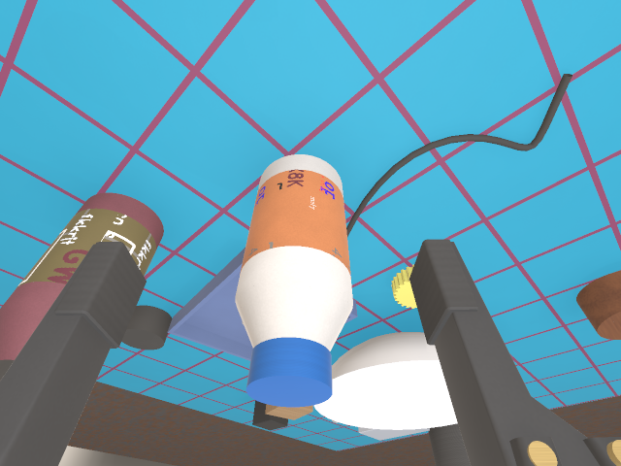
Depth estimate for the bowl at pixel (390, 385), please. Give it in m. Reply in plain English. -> The bowl at pixel (390, 385) is at a depth of 0.376 metres.
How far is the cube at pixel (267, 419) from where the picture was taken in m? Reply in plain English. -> The camera is separated from the cube at pixel (267, 419) by 0.411 metres.
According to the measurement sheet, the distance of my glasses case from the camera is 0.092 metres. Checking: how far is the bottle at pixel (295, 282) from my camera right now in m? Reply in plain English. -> The bottle at pixel (295, 282) is at a depth of 0.119 metres.
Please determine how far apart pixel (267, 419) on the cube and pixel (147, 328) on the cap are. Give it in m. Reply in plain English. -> The straight-line distance between pixel (267, 419) on the cube and pixel (147, 328) on the cap is 0.224 metres.
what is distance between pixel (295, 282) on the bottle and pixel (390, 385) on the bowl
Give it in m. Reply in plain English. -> Measured point to point, pixel (295, 282) on the bottle and pixel (390, 385) on the bowl are 0.317 metres apart.
